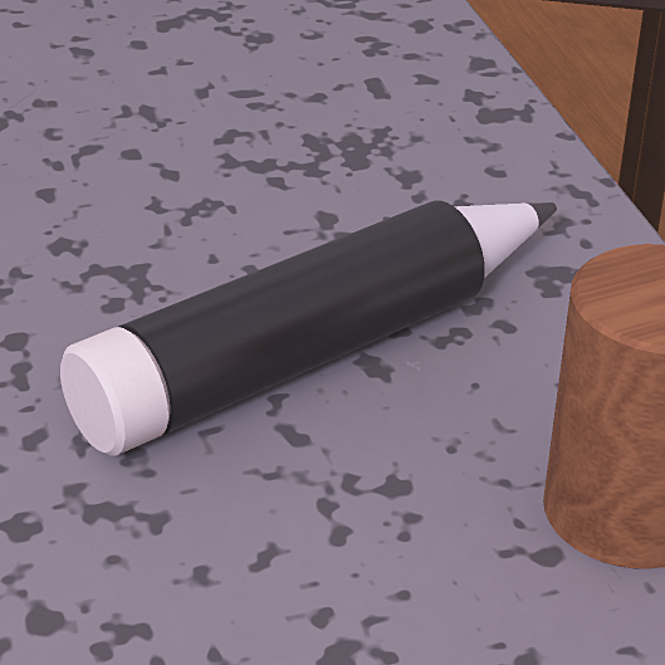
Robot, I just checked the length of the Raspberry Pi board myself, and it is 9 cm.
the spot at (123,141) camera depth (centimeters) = 35
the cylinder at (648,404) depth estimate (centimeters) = 24
